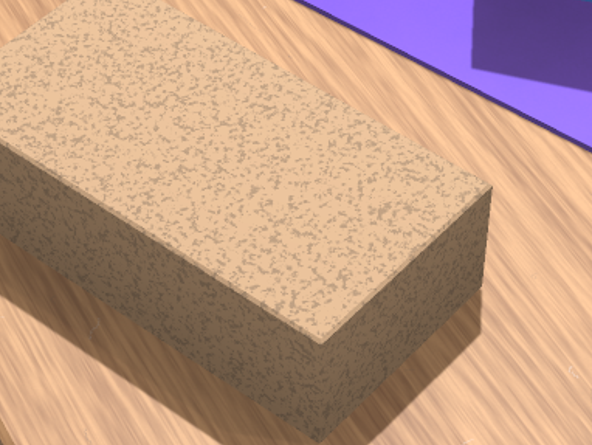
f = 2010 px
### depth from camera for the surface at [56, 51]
508 mm

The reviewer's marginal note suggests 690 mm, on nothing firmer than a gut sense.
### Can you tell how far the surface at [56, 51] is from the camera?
508 mm

